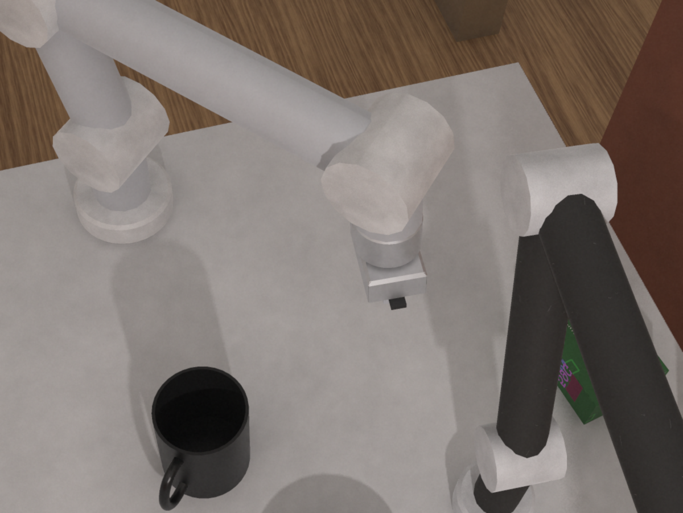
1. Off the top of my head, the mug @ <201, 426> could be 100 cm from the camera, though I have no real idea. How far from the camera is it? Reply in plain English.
Close to 104.9 cm.
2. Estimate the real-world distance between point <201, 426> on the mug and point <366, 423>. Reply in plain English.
I'd say 17.2 cm.
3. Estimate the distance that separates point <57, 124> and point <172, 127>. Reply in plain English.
About 25.5 cm, straight-line.
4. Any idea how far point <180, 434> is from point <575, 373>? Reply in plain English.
I'd say 41.4 cm.
